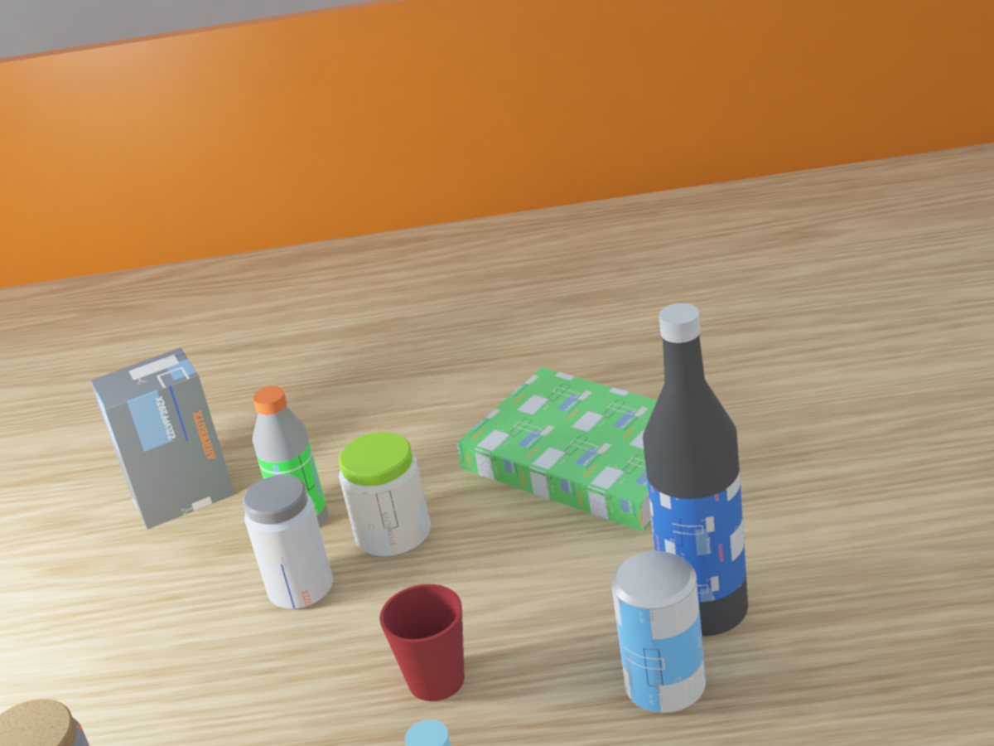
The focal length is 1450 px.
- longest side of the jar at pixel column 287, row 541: 12.6 cm
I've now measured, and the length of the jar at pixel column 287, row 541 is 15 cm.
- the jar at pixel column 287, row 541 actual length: 15 cm
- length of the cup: 11.4 cm
